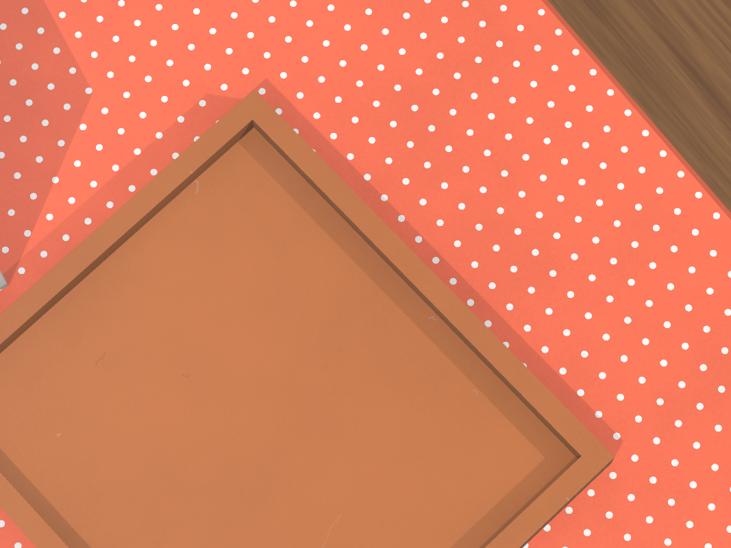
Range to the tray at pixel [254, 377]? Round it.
68 centimetres
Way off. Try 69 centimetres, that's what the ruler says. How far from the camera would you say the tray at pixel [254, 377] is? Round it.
69 centimetres
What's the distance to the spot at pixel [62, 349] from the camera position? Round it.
69 centimetres
